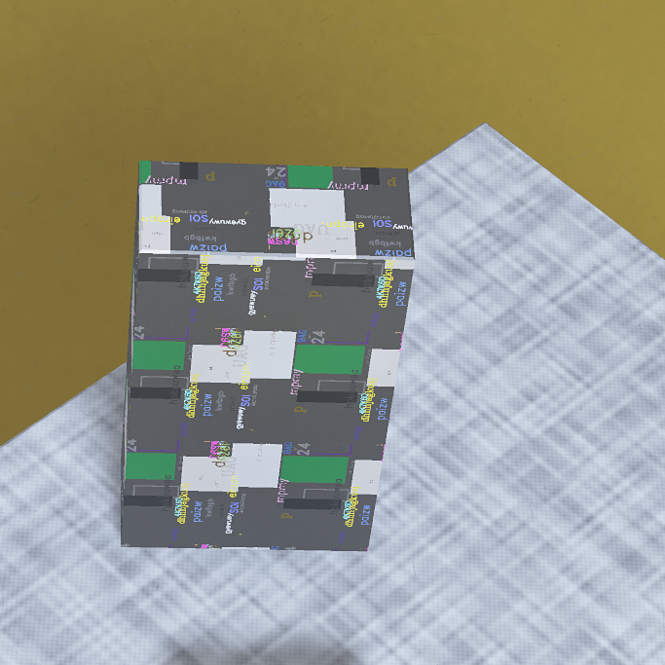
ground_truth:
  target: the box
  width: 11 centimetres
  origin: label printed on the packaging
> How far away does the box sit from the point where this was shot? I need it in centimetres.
126 centimetres.
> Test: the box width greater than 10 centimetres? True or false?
True.
